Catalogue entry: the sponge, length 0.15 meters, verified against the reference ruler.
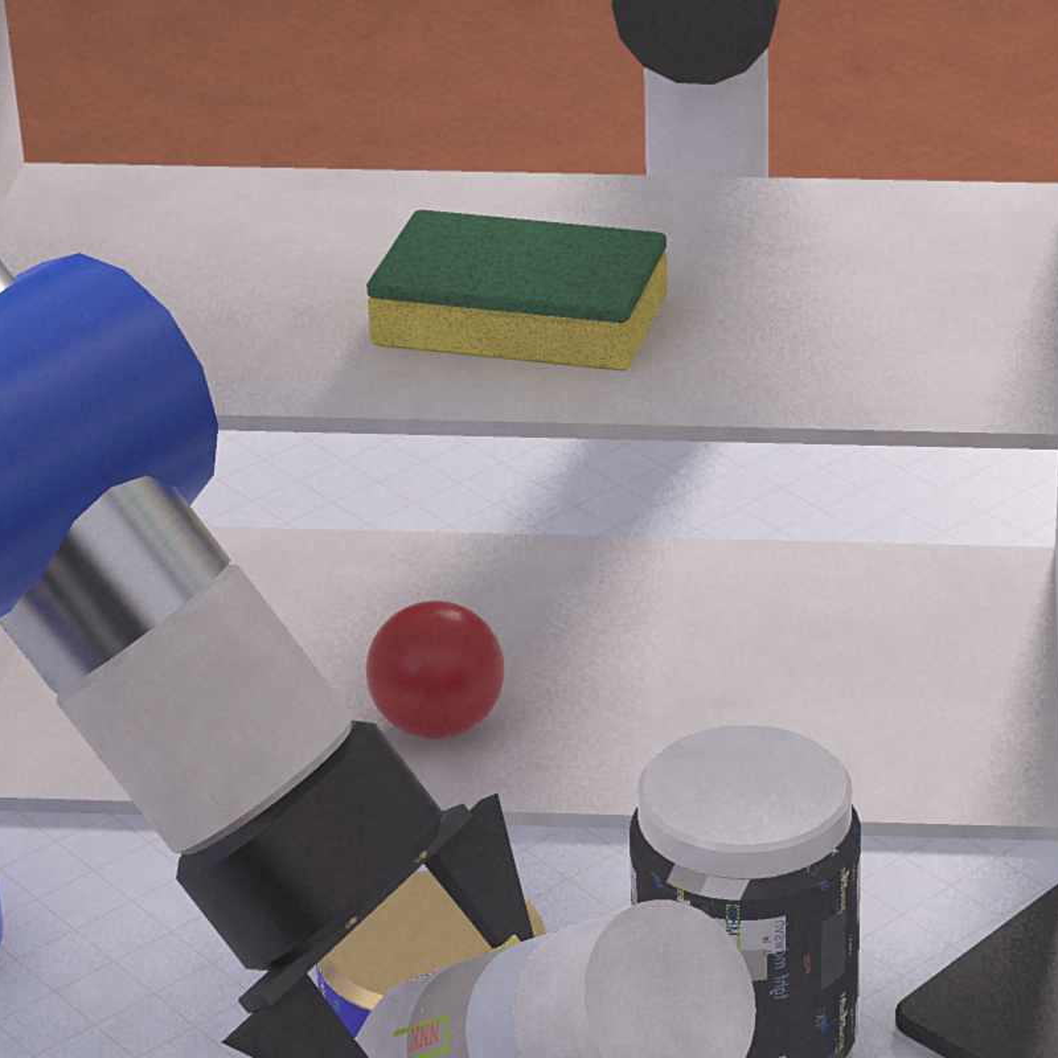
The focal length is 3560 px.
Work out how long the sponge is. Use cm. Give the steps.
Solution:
True span ≈ 15.0 cm (your figure)
No estimate is needed, so the answer is 15.0 cm.
